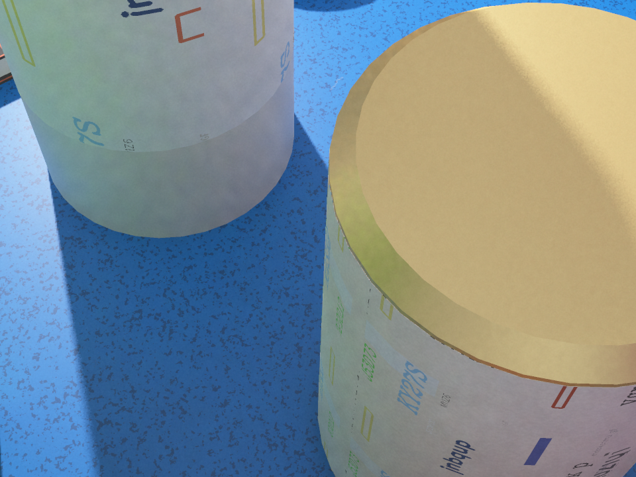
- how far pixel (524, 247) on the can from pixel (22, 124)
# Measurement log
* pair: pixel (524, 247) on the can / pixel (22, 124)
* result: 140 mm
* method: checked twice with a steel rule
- It comes to 140 mm.
